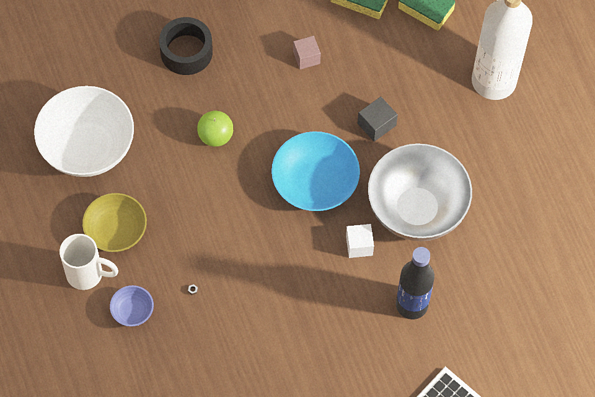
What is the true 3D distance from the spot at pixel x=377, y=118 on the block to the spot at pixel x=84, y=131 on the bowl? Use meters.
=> 0.56 m
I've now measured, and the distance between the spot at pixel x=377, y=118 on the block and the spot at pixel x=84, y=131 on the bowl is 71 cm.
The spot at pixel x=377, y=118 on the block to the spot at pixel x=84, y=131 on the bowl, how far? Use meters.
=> 0.71 m
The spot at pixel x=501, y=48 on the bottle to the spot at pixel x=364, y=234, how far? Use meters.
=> 0.54 m
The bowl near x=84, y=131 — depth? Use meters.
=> 4.3 m
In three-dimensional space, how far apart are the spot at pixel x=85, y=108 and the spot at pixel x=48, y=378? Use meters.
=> 0.68 m
